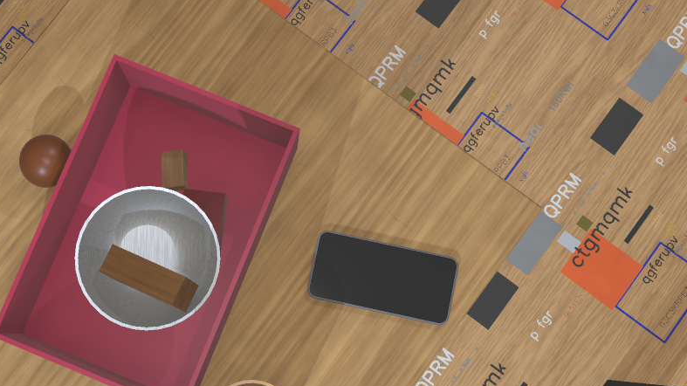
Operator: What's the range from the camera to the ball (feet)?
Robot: about 4 feet
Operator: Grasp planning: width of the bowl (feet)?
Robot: about 0.5 feet
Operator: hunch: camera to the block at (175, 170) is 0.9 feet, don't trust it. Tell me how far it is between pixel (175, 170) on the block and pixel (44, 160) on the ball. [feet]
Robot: about 0.4 feet
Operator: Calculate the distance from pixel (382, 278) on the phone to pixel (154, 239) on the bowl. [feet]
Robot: about 0.8 feet
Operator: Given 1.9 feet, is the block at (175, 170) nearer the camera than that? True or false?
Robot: false
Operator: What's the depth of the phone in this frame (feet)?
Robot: about 4.1 feet
